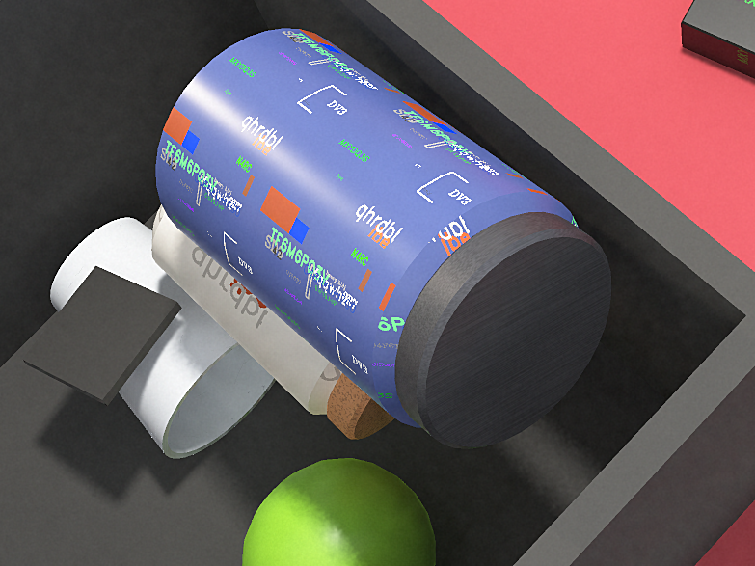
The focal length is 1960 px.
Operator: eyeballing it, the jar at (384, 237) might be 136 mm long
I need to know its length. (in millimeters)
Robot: 168
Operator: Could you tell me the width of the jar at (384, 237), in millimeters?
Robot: 86
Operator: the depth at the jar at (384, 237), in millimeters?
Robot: 609
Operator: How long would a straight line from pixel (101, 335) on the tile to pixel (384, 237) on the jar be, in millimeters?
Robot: 225
